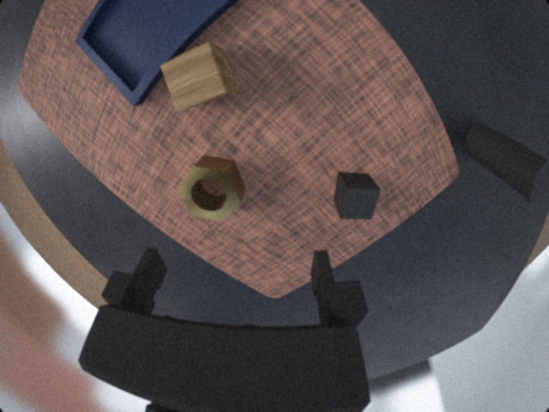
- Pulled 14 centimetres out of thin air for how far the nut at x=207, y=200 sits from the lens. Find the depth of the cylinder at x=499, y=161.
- Approx. 8.7 centimetres
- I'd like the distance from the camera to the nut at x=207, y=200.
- Approx. 14.9 centimetres
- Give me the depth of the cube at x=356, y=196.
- Approx. 12.6 centimetres
